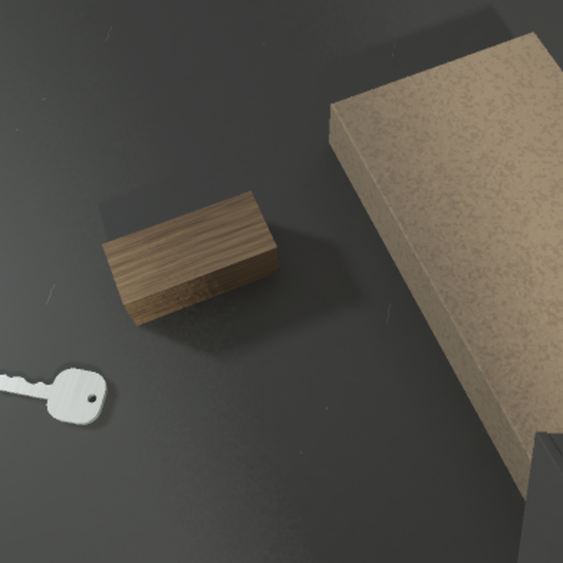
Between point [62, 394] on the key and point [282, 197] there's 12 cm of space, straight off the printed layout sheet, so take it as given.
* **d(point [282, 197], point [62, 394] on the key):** 12 cm
